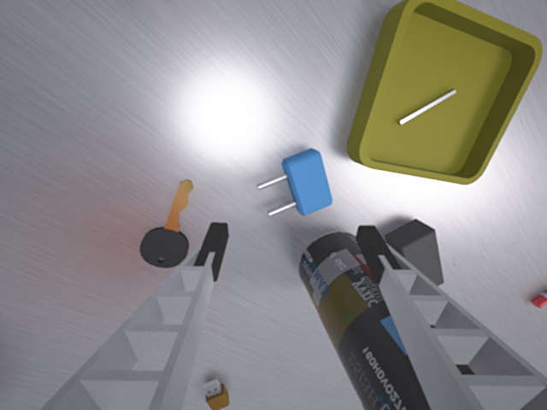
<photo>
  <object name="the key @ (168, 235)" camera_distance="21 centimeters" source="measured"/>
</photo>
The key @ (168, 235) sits 21 centimeters from the camera.
